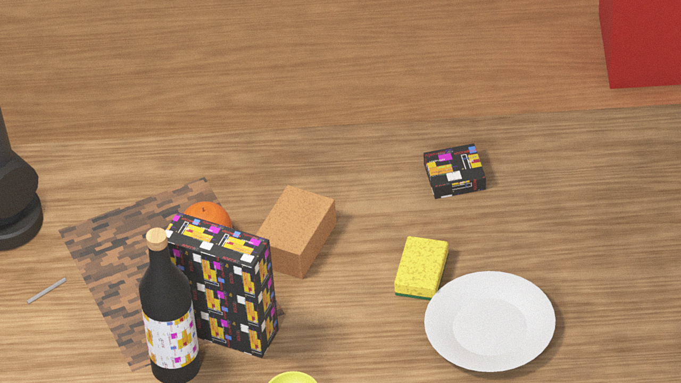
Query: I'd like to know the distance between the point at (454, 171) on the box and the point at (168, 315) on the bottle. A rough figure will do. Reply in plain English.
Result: About 0.6 metres apart.
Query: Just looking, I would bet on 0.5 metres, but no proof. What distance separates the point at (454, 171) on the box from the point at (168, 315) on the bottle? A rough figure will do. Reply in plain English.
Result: About 0.6 metres.
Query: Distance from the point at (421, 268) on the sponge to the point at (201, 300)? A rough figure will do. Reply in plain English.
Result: I'd say 0.4 metres.
